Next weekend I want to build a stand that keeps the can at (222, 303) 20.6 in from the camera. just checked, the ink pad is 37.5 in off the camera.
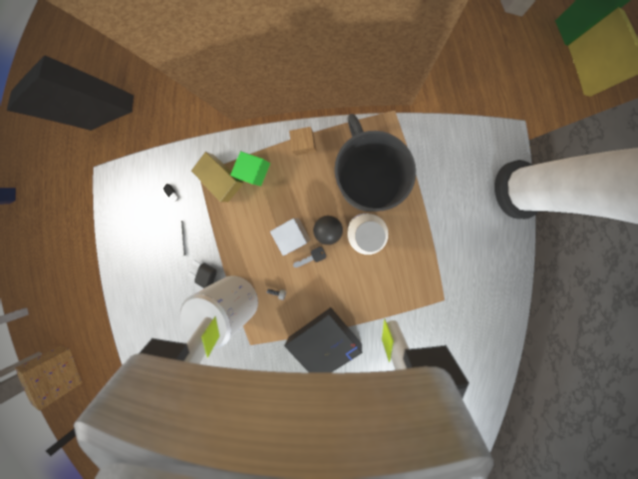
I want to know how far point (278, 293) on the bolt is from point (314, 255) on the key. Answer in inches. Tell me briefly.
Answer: The distance is about 3 in.
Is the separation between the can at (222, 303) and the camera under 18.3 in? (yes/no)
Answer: yes
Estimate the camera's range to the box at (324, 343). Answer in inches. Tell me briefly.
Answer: 14.4 in or so.
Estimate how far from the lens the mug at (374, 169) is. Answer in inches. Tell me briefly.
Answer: It's 14.3 in away.
